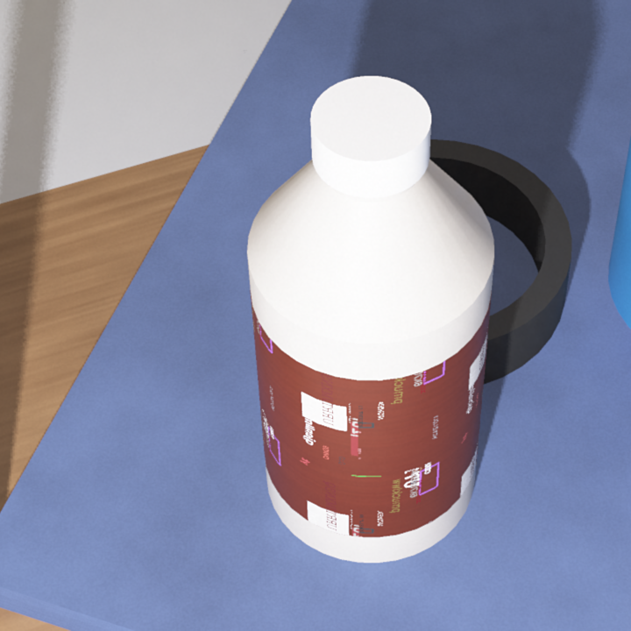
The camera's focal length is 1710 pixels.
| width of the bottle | 6.5 centimetres. |
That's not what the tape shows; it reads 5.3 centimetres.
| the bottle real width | 5.3 centimetres. |
